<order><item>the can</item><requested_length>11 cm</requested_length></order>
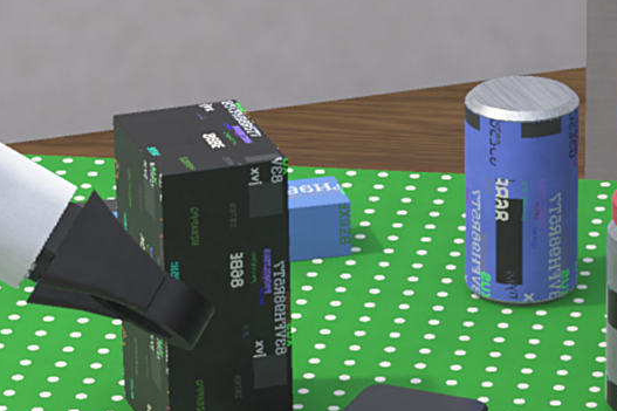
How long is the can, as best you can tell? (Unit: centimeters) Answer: 13 centimeters
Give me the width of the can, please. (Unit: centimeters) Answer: 7 centimeters
